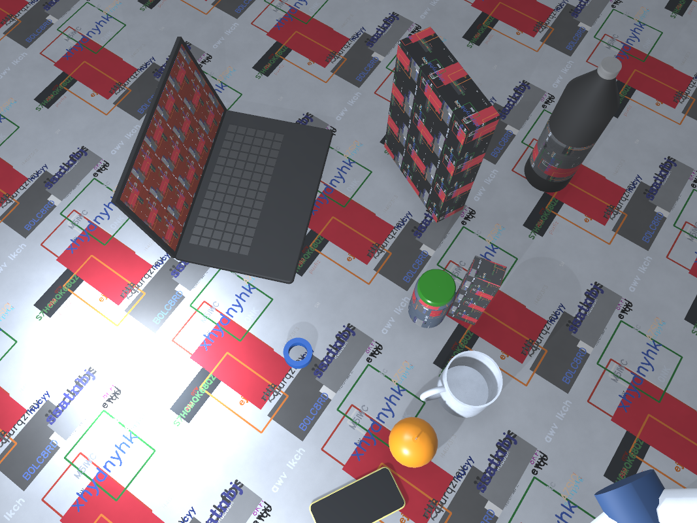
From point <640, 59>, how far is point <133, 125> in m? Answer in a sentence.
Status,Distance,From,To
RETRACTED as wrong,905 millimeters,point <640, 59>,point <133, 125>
Point <640, 59> and point <133, 125> are 1.049 meters apart.
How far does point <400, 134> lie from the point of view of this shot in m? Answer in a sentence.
In camera coordinates, point <400, 134> has a depth of 1.173 meters.
